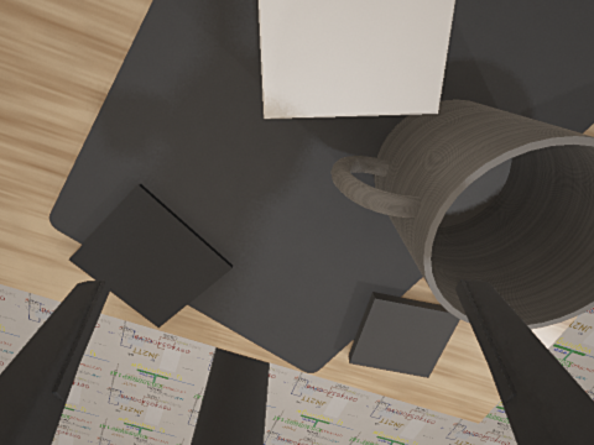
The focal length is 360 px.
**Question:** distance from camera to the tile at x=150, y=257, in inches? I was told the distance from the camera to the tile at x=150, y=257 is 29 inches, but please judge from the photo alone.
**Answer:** About 10.9 inches

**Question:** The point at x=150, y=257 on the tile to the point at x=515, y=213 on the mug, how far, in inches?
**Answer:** About 10.1 inches

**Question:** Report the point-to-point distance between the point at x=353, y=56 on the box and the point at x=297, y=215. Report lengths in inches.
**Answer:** About 5.3 inches

